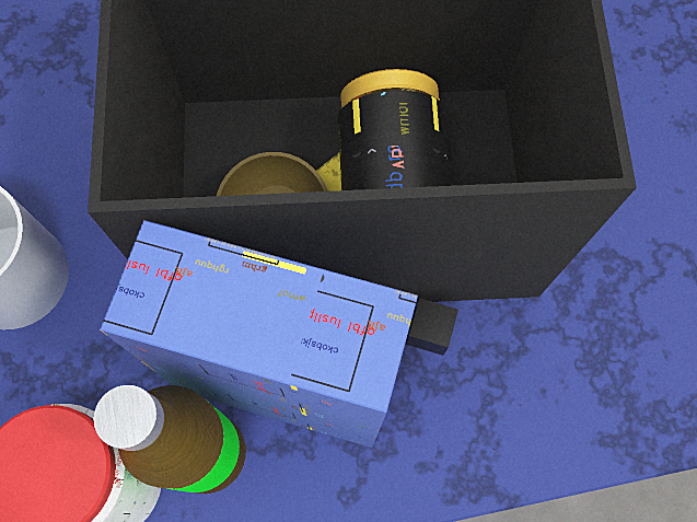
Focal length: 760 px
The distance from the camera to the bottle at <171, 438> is 16 inches.
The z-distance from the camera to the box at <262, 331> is 16 inches.
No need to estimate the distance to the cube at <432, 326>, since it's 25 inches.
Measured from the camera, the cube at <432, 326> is 25 inches away.
